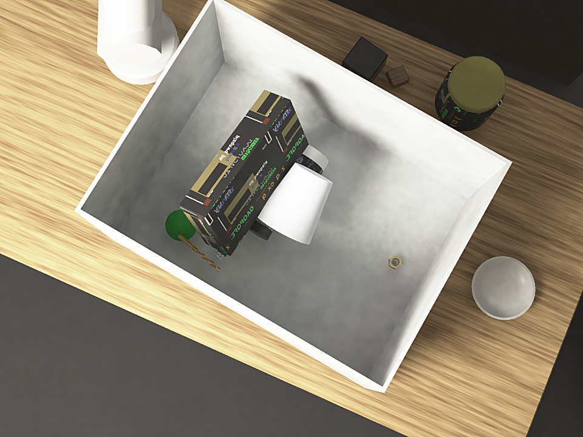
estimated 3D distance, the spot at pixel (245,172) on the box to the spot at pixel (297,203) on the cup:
8.2 centimetres
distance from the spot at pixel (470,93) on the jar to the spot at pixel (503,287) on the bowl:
26.8 centimetres
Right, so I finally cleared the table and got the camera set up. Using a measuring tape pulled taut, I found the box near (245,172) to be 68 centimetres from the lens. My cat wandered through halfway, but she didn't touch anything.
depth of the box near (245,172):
68 centimetres
